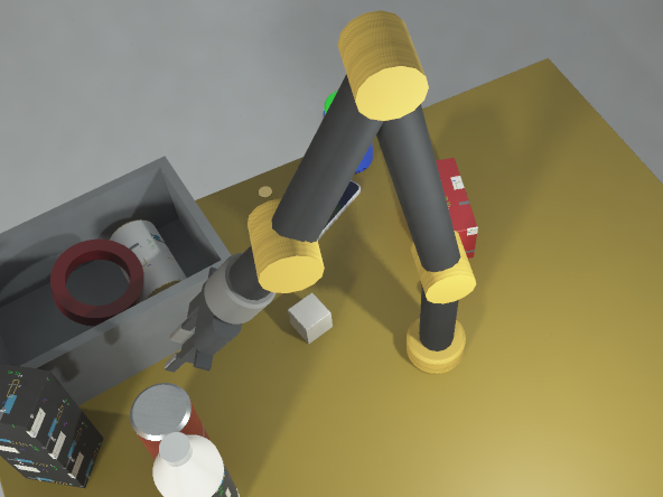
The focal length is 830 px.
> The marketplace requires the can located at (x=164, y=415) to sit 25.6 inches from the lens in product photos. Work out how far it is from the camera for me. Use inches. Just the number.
35.2
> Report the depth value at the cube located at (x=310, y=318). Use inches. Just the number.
41.4
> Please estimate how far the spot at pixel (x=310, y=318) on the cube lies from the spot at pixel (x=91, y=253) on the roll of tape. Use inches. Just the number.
11.2
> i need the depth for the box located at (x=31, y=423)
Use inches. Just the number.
32.5
